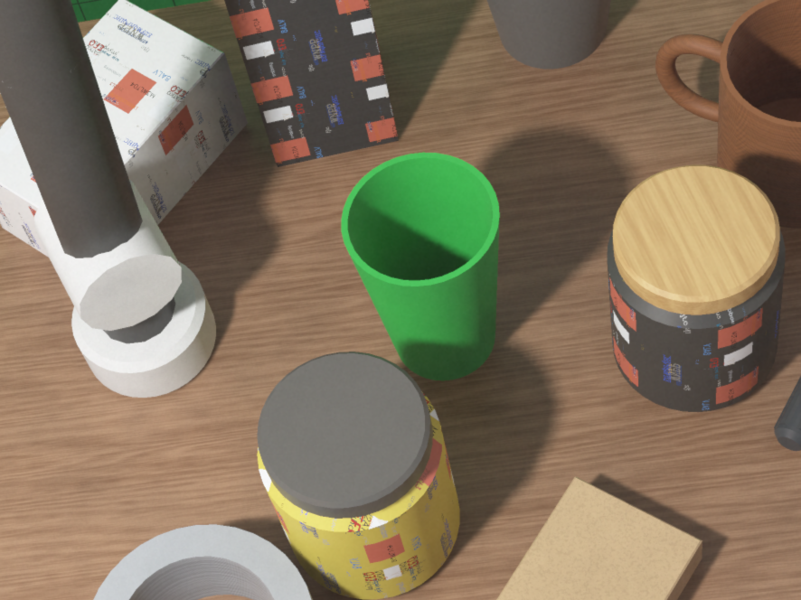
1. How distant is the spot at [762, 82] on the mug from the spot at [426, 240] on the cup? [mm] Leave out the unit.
197
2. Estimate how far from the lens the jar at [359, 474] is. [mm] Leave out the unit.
825
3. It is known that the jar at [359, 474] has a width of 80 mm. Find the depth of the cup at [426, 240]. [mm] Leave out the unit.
944
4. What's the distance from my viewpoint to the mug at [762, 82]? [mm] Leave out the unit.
980
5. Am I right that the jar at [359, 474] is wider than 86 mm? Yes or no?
no
